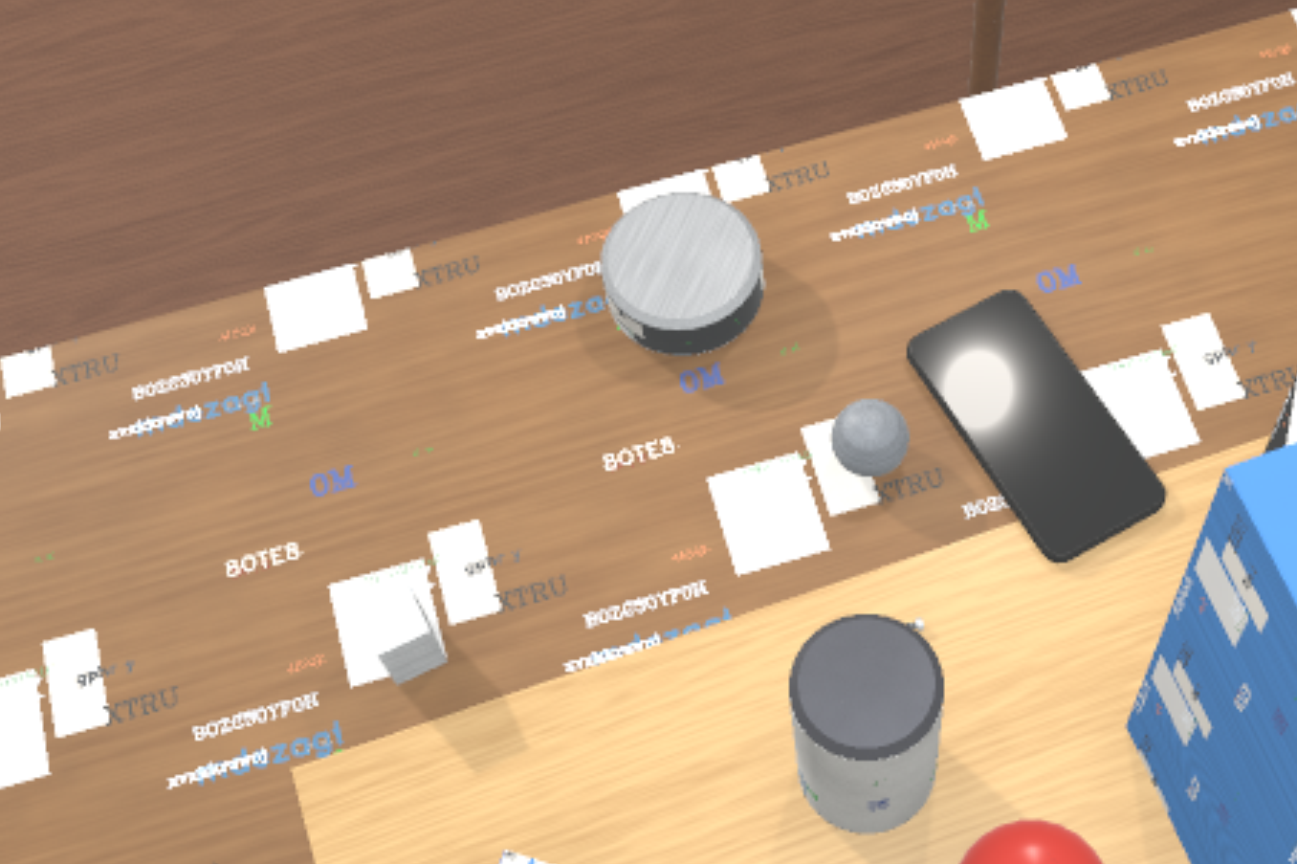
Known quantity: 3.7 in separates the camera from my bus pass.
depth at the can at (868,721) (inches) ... 31.1
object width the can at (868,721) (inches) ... 2.4
